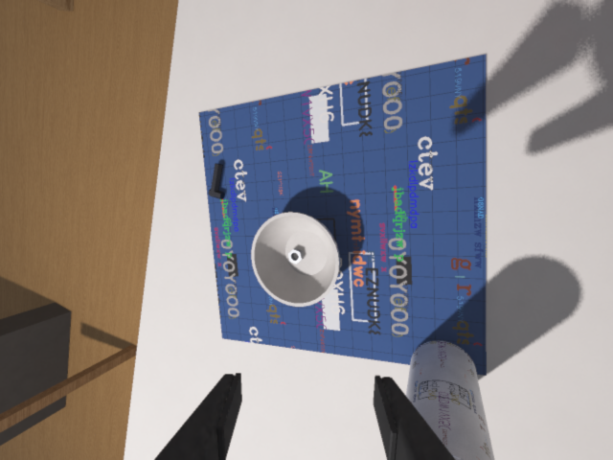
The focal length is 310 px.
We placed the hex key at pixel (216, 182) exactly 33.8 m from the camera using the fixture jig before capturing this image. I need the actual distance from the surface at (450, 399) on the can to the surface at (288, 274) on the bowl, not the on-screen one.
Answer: That's roughly 17.3 centimeters.
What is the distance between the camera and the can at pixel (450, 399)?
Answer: Maybe 20 centimeters.
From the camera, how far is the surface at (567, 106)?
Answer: It's roughly 22.5 centimeters from the lens.
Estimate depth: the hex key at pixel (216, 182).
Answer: Roughly 33.8 centimeters. The 33.8 m figure must have the wrong number or unit.
